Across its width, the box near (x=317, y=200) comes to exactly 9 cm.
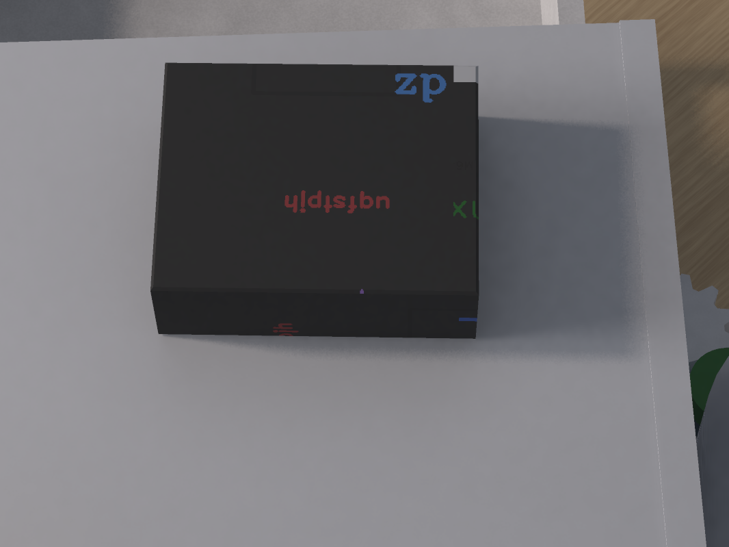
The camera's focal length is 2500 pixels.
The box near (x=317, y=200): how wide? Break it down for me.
True span = 9.0 cm (as stated)
There's nothing to calculate: the width is 9.0 cm.
